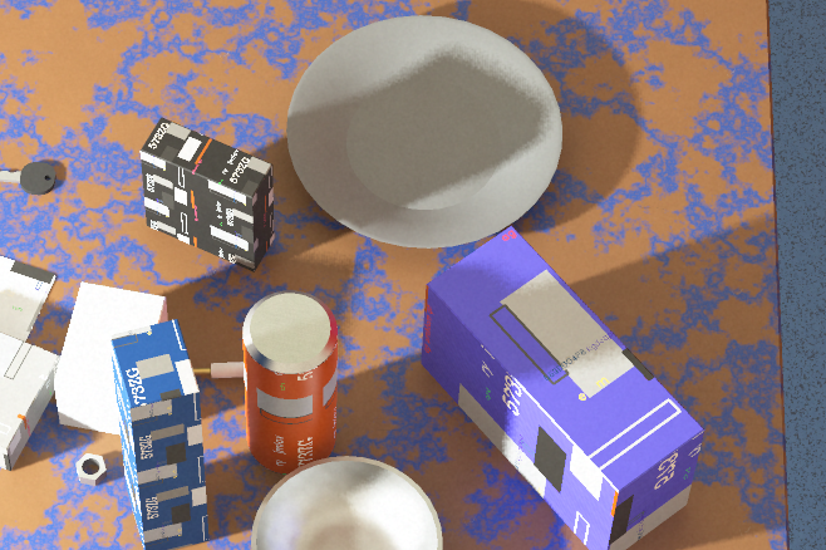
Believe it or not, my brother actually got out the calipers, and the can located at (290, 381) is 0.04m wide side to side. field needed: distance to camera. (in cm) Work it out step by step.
Real span = 4.0 cm (as stated)
Edge pixels: (245, 382), (337, 382)
Span in pixels = 337 - 245 = 92 px
Focal length: about 3130 px
Distance = focal length * real span / span in pixels = 3130 * 4.0 / 92 = 136.1 cm
